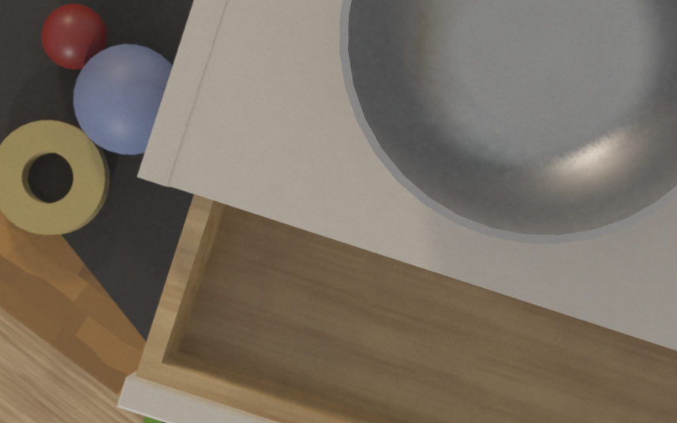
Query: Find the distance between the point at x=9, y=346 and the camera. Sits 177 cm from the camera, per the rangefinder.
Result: 177 cm
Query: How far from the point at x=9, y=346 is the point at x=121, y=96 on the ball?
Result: 79 cm
